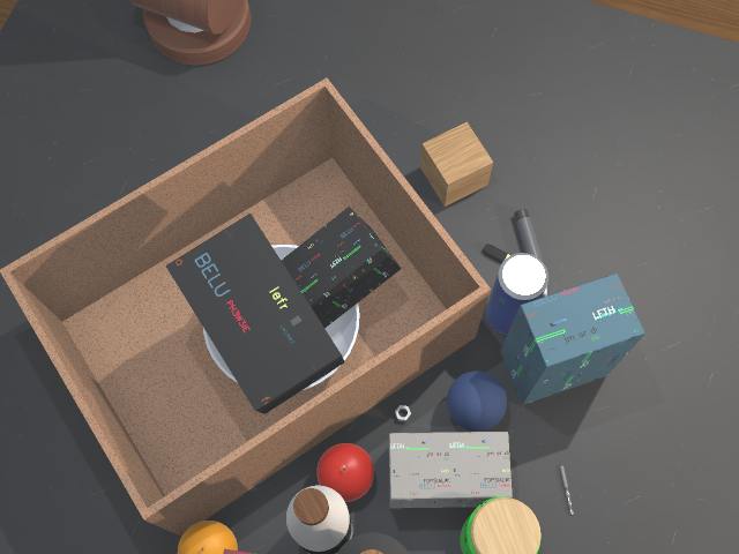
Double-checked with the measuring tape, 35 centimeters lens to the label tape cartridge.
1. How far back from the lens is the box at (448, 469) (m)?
0.962
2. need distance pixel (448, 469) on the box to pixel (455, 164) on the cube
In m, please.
0.362
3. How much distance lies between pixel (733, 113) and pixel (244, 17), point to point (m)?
0.644
